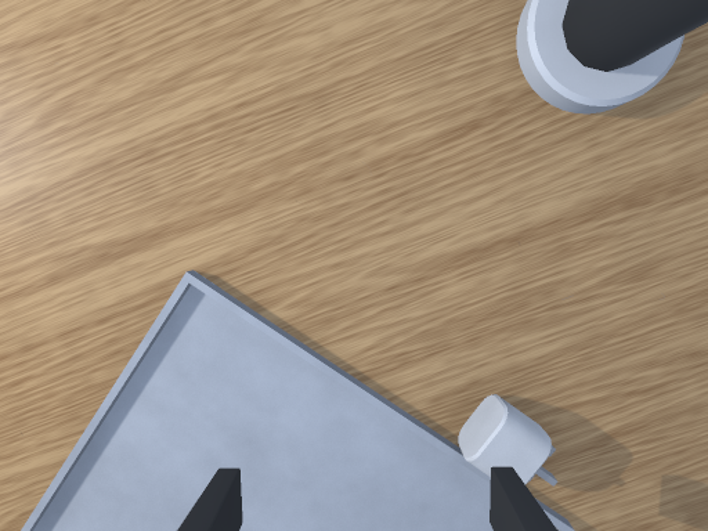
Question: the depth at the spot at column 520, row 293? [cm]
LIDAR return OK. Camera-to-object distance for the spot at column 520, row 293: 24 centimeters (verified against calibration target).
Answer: 24 centimeters

